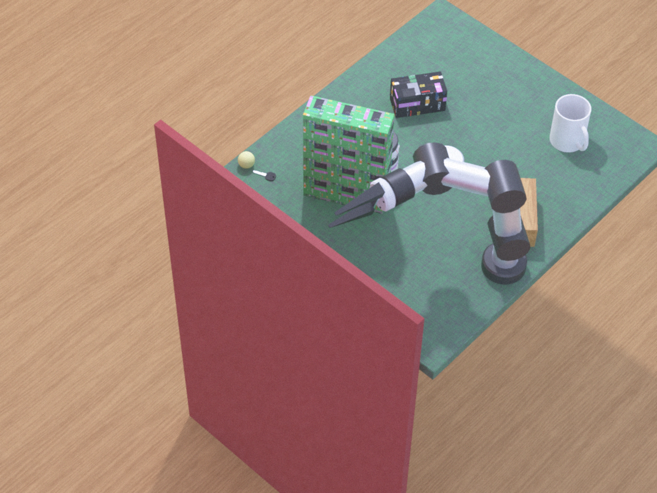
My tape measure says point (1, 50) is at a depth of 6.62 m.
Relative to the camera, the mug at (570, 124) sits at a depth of 4.63 m.
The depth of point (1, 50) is 6.62 m.
